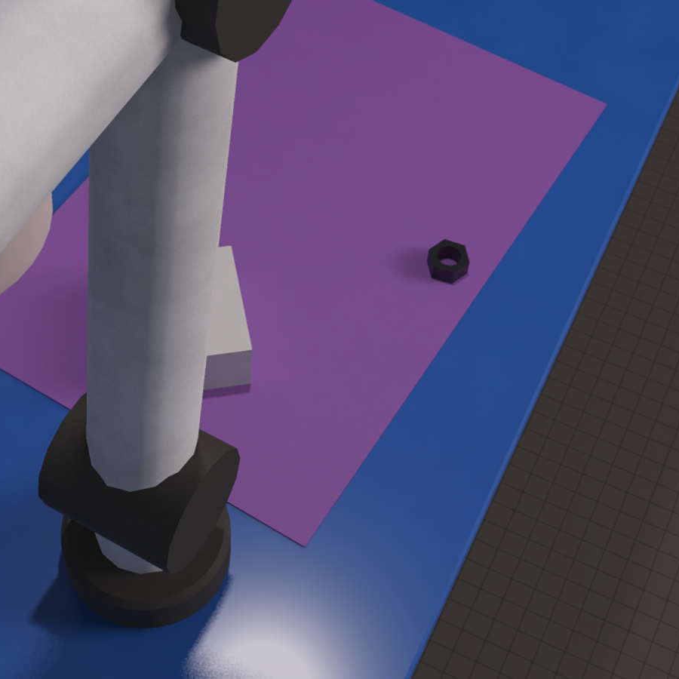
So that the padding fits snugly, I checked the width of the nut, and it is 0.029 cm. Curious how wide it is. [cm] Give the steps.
0.029 cm can't be right, so I'll go by the picture.
Depth ≈ 96.3 cm
Edge pixels: (428, 255), (468, 267)
Span in pixels = √((468 − 428)² + (267 − 255)²) = 42 px
Focal length ≈ 1390 px
True span = depth × span in pixels ÷ focal length = 96.3 × 42 ÷ 1390 = 2.9 cm
